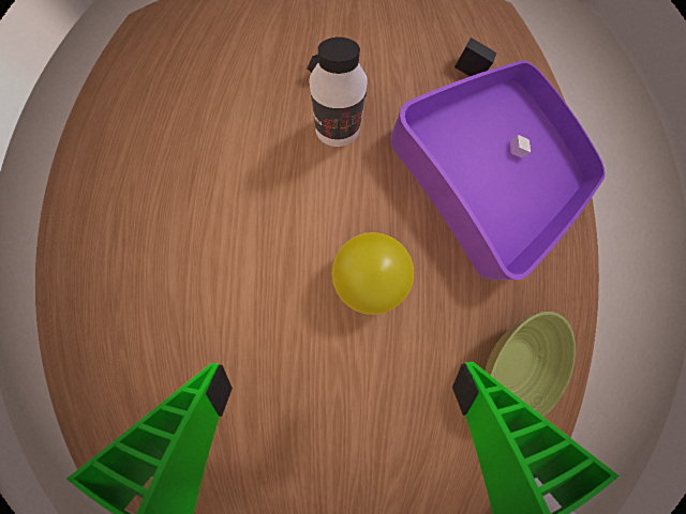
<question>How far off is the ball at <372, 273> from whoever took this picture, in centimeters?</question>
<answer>17.7</answer>
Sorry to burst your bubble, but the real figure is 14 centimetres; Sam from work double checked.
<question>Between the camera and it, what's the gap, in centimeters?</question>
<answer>14</answer>
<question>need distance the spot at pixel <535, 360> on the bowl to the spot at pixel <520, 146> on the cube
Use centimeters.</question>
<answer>20.4</answer>
